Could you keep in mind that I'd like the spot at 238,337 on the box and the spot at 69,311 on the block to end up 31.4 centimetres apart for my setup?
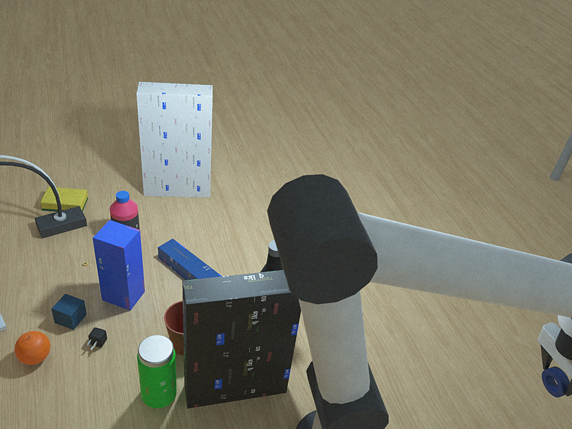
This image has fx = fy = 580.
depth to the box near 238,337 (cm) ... 98.9
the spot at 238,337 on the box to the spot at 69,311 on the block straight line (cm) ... 41.1
